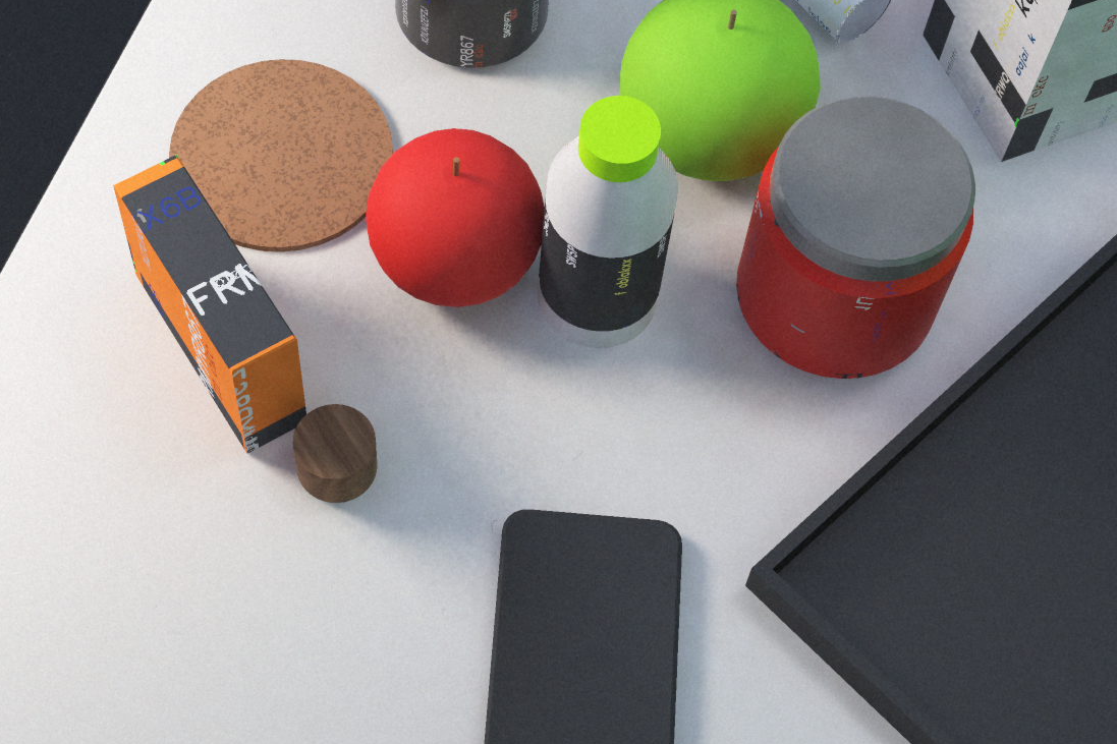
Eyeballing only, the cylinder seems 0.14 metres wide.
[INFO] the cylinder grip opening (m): 0.032
